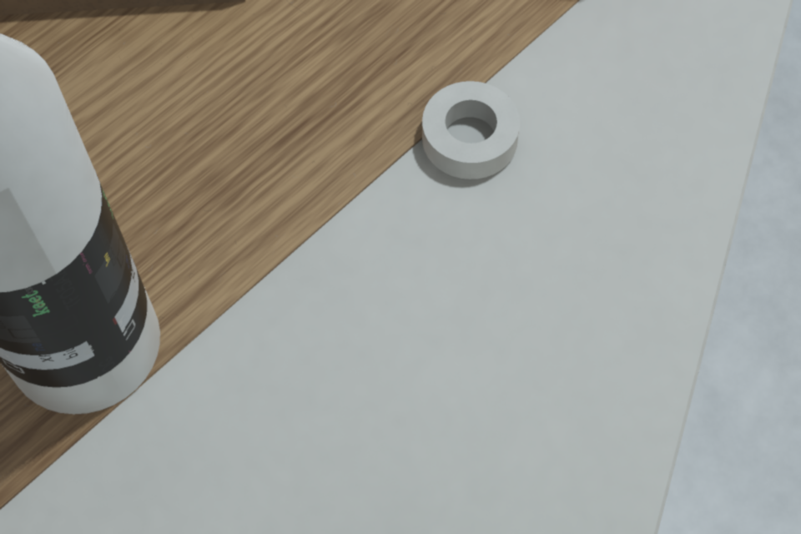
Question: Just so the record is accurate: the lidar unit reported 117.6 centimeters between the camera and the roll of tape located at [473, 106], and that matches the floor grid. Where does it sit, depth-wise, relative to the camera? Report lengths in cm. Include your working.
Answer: Depth = 117.6 cm, as given
Answer: 117.6 cm
